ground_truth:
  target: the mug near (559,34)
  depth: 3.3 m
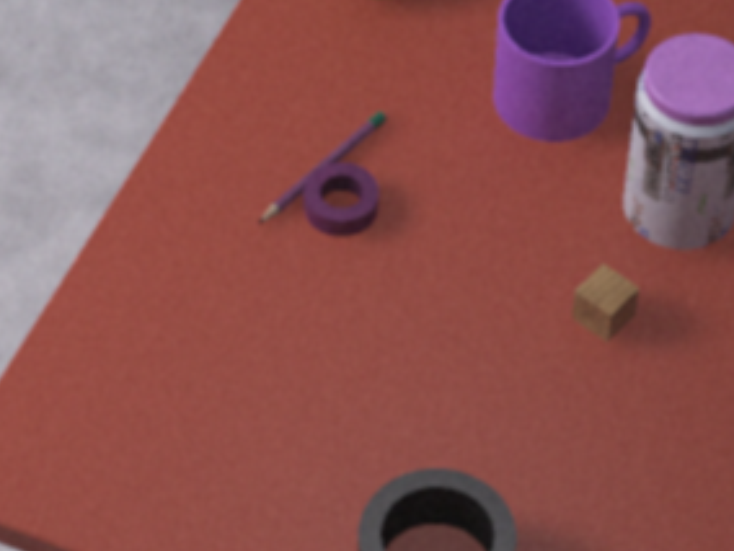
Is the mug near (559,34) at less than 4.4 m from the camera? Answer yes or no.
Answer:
Yes.
